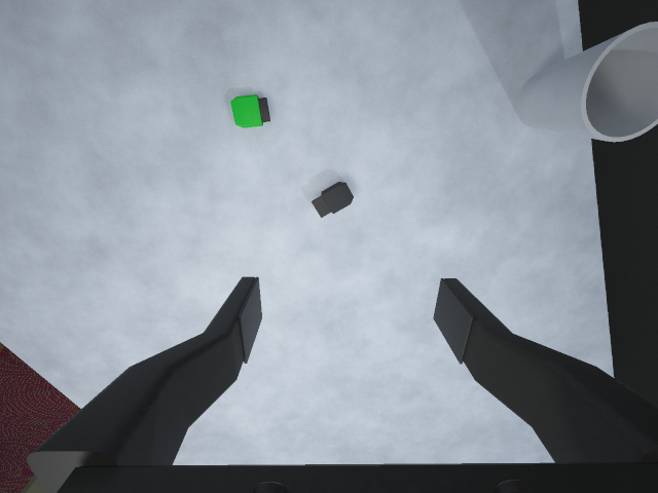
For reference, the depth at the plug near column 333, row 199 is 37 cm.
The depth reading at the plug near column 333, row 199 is 37 cm.
